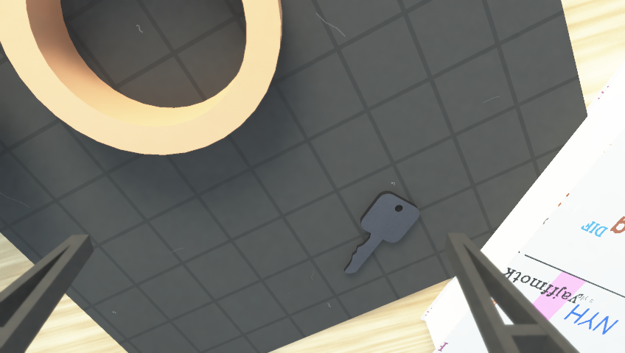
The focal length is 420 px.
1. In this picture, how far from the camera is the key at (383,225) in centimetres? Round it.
22
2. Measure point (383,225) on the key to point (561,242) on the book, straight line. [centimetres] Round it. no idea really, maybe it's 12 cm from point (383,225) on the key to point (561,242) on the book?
8
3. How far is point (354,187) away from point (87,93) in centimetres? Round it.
12
